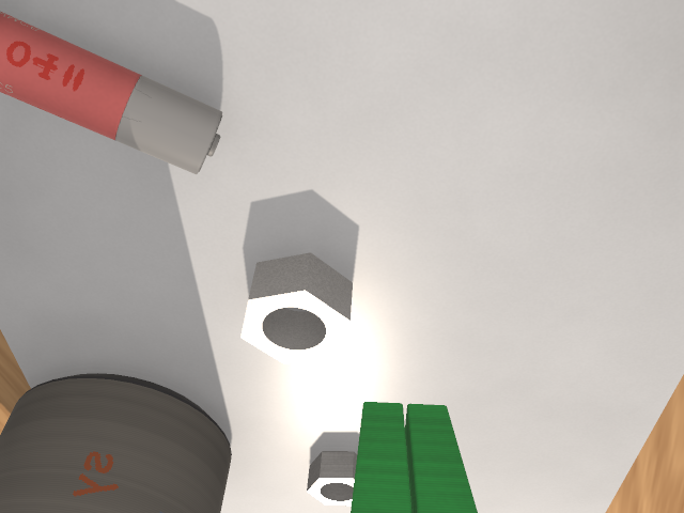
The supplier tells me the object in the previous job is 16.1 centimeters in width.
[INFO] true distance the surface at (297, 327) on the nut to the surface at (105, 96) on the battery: 8 centimeters.
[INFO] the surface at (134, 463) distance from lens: 18.8 centimeters.
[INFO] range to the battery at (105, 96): 12.9 centimeters.
